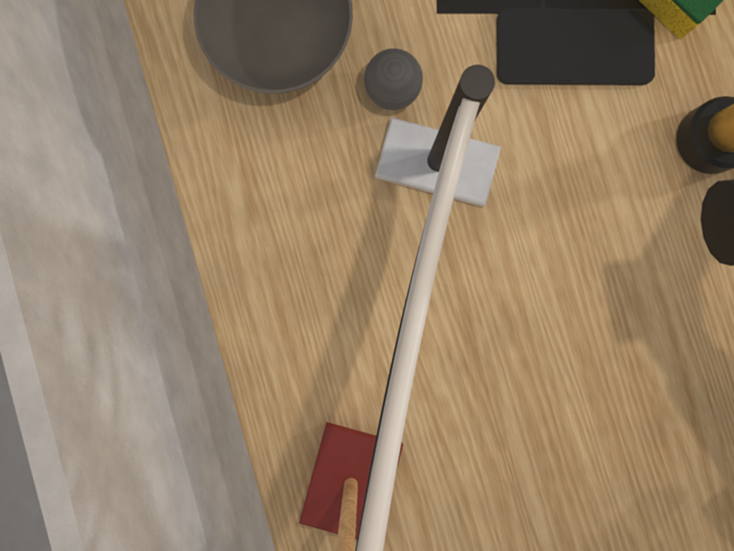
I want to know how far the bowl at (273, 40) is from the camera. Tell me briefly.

Close to 624 mm.

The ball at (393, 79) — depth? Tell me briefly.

Maybe 571 mm.

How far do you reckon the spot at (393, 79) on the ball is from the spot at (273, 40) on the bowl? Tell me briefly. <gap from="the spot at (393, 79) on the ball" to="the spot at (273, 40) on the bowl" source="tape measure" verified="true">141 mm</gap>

That's given as 141 mm.

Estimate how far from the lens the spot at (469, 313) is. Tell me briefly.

The depth is 615 mm.

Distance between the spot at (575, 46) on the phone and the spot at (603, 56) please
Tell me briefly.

It comes to 29 mm.

